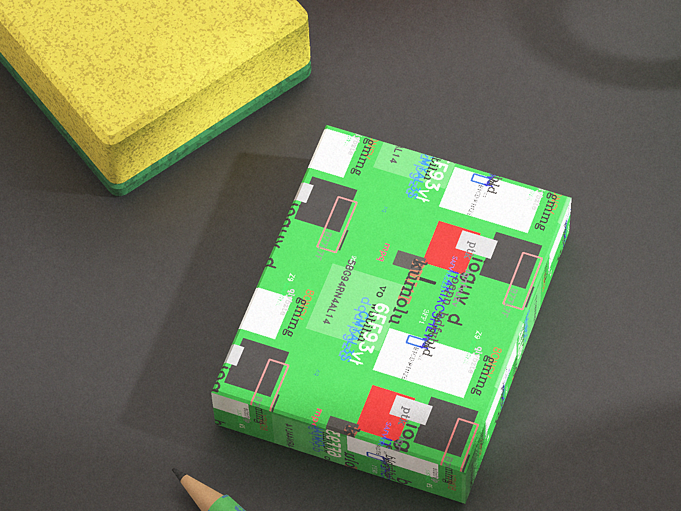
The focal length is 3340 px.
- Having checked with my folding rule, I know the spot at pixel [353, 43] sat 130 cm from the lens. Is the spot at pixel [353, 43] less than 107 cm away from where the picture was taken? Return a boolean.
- False
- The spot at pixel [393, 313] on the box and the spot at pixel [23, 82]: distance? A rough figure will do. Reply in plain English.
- 18 cm
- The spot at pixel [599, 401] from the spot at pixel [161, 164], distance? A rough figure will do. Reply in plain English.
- It comes to 19 cm.
